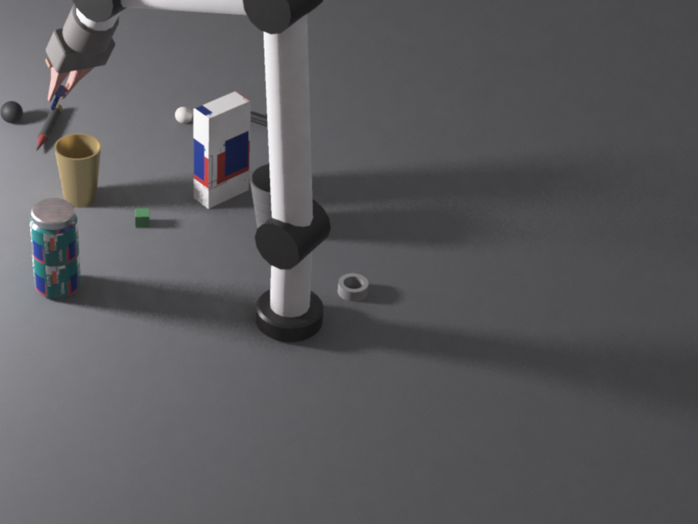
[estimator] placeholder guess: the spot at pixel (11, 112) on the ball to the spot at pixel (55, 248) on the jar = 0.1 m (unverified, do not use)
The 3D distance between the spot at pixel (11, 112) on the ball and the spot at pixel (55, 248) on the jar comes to 0.51 m.
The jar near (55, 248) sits 2.66 m from the camera.
